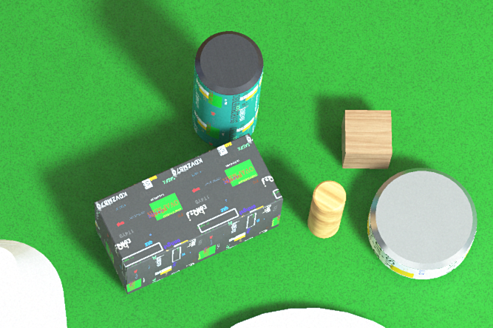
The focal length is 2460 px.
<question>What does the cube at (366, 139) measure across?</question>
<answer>0.04 m</answer>
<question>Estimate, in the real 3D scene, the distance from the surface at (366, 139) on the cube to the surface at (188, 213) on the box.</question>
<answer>0.17 m</answer>
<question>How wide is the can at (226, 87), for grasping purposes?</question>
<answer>0.05 m</answer>
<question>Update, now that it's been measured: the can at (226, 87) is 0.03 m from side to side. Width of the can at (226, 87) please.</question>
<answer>0.03 m</answer>
